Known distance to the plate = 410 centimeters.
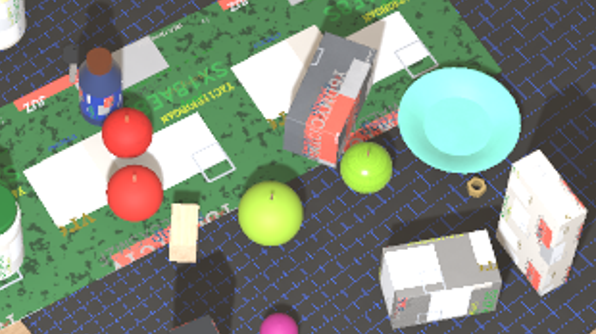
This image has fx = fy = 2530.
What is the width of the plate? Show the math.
Depth ≈ 410.0 cm (as stated)
Edge pixels: (398, 119), (520, 119)
Size in pixels = 520 − 398 = 122 px
Actual size = depth × size in pixels ÷ focal length = 410.0 × 122 ÷ 2530 = 19.8 cm
